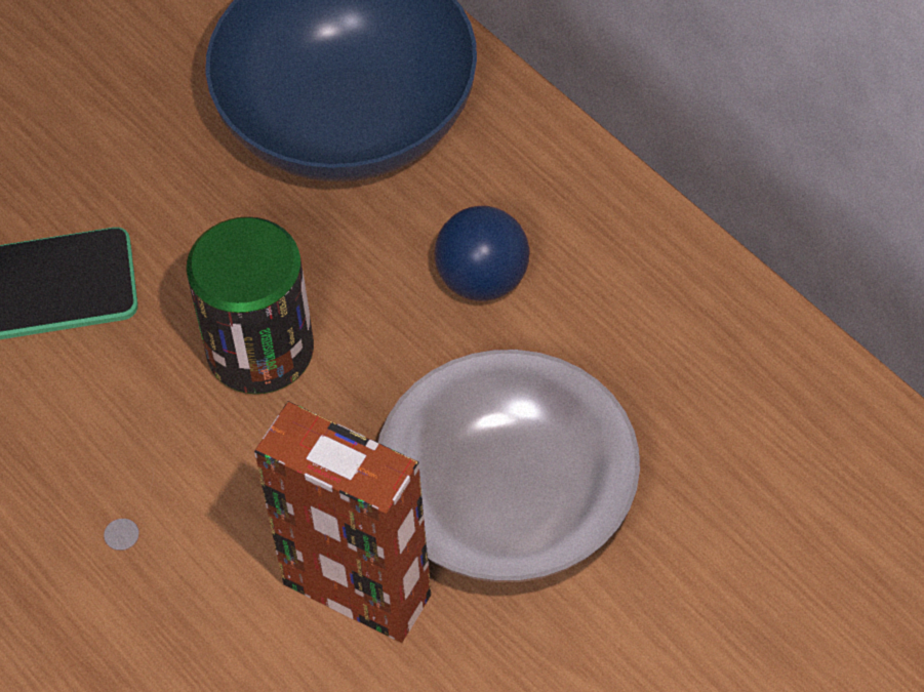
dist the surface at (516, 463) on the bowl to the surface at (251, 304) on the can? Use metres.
about 0.21 m
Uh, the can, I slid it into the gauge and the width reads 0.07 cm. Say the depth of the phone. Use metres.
about 1.61 m
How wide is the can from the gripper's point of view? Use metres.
It looks closer to 0.07 m, so I'd double-check that 0.07 cm.
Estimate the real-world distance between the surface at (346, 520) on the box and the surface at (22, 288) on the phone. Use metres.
about 0.38 m
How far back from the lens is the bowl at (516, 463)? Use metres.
about 1.52 m
